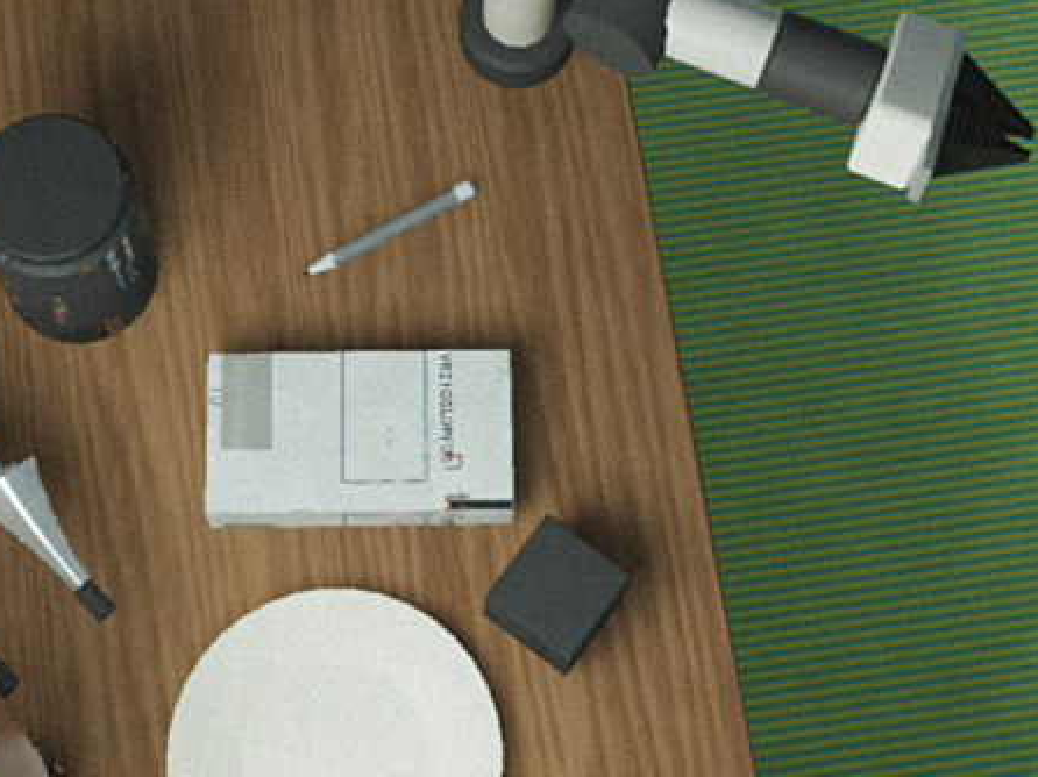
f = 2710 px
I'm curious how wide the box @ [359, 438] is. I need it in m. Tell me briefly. 0.1 m, roughly.
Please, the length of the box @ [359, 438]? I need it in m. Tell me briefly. Roughly 0.17 m at its longest.
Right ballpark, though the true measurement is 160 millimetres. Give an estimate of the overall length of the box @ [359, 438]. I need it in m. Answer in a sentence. No need to estimate: it's 0.16 m.
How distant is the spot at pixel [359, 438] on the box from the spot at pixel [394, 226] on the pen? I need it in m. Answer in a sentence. I get 0.13 m.
